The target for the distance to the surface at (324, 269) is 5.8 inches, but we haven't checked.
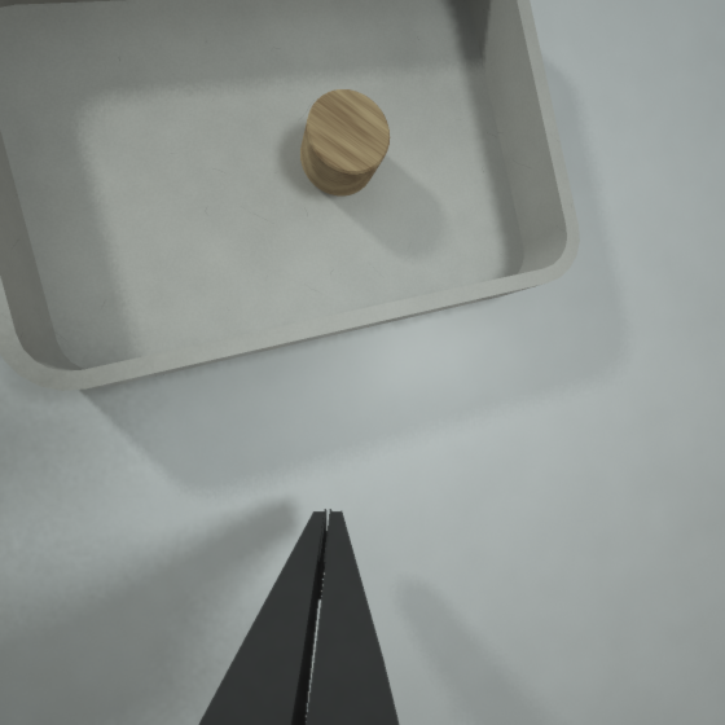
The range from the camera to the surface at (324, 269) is 6.6 inches.
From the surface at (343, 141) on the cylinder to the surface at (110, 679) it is 7.7 inches.
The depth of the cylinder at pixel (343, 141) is 5.9 inches.
